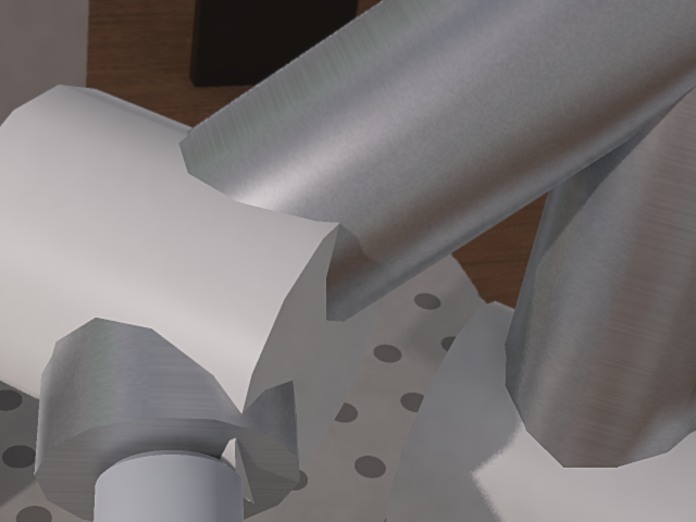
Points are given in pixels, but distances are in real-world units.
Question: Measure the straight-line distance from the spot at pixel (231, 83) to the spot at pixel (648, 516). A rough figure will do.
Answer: 226 cm.

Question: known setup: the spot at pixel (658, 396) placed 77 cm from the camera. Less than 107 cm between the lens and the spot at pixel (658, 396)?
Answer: Yes.

